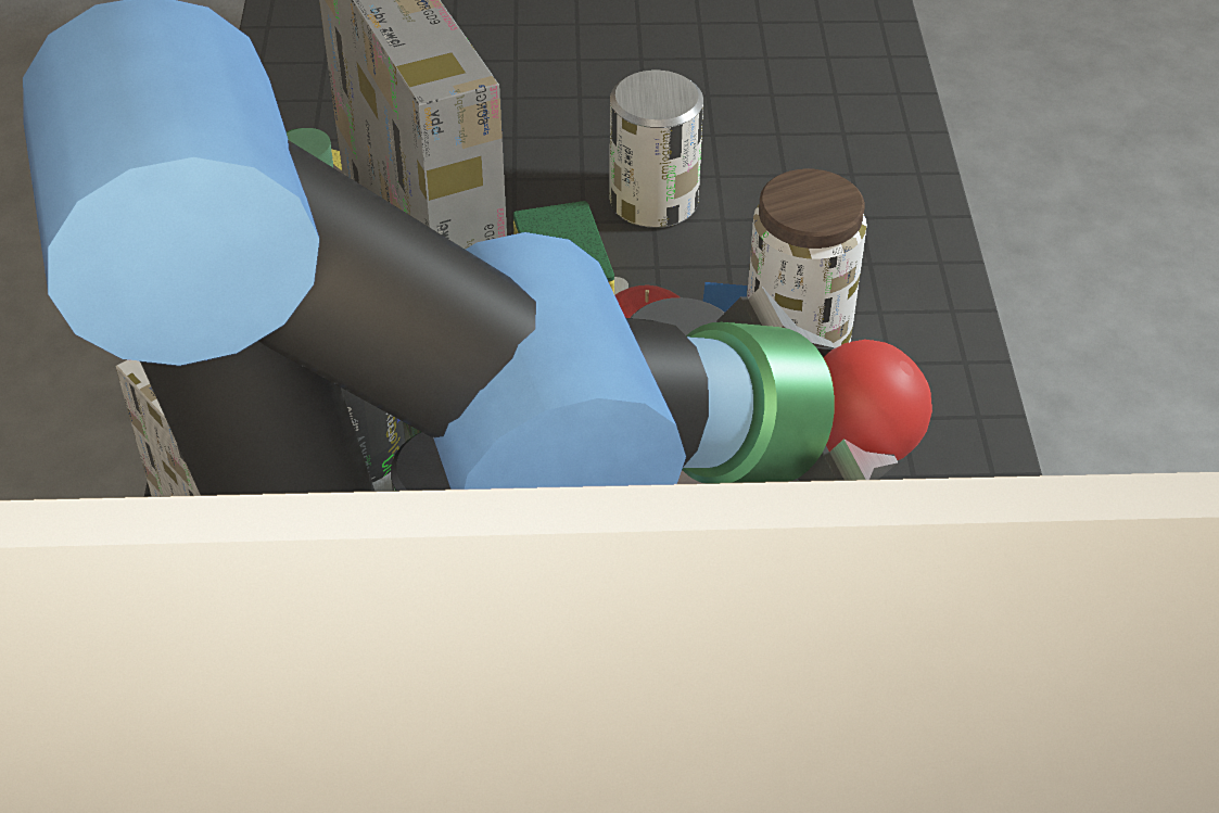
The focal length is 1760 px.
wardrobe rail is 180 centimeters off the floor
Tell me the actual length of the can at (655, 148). 12.6 centimeters
